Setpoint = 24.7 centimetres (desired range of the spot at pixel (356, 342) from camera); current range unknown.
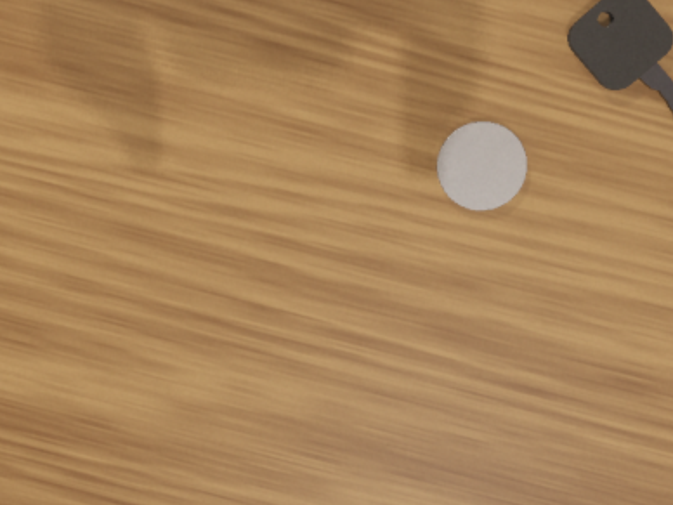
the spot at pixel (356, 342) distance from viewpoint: 21.4 centimetres
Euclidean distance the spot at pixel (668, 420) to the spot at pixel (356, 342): 9 centimetres
